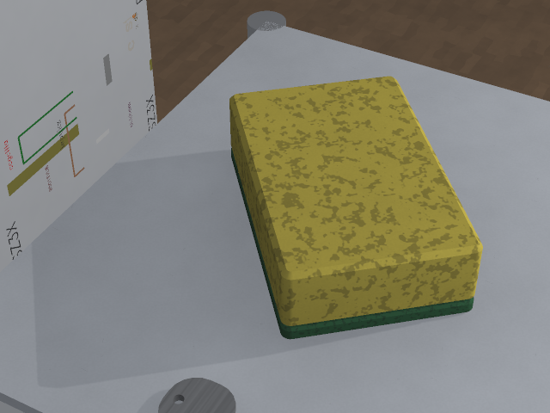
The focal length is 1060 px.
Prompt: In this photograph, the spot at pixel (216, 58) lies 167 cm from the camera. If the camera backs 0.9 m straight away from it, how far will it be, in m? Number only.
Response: 2.57

